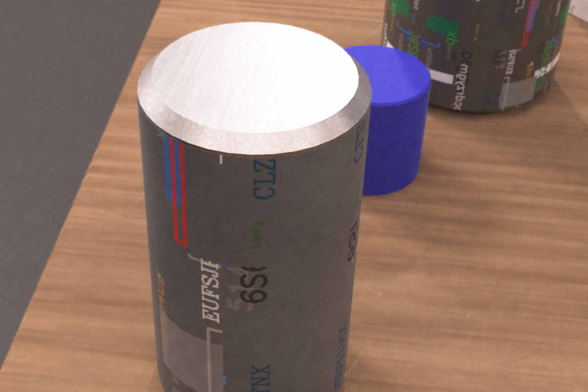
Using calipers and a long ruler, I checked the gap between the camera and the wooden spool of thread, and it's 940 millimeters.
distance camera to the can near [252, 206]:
274 millimeters
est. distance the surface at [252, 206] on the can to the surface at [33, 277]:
1163 millimeters
